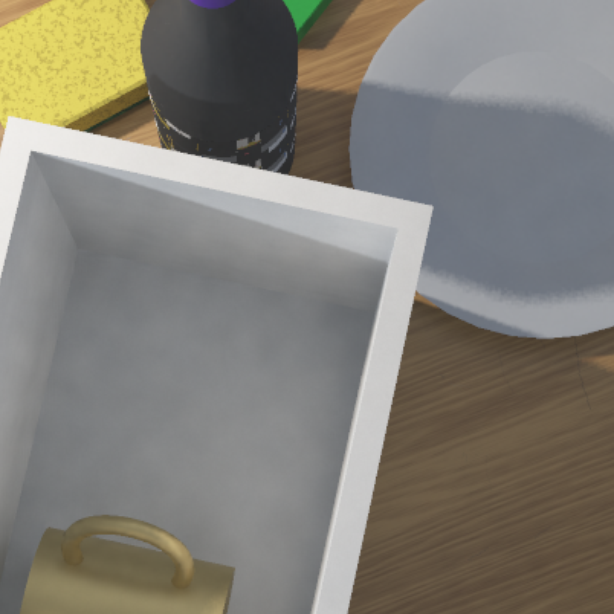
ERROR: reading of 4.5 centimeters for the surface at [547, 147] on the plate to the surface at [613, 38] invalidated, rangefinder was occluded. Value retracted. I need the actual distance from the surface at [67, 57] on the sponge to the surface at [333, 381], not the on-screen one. 23.4 centimeters
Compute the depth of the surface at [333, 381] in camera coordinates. 111.7 centimeters
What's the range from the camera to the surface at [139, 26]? 111.8 centimeters
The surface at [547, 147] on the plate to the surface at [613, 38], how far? 7.3 centimeters
